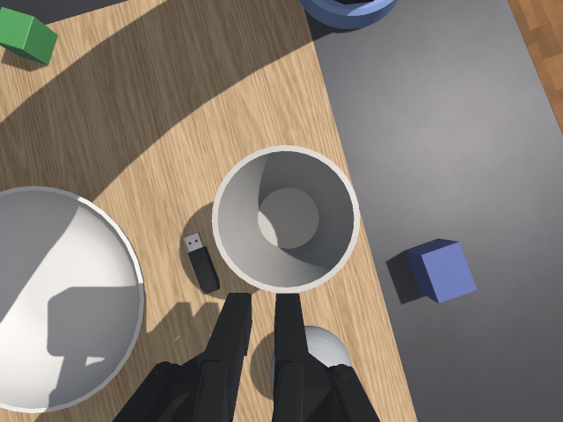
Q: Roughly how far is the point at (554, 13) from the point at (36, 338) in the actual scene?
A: 166.5 centimetres
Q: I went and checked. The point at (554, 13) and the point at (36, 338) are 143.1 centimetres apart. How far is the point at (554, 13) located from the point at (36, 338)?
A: 143.1 centimetres
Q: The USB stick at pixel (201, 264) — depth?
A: 21.7 centimetres
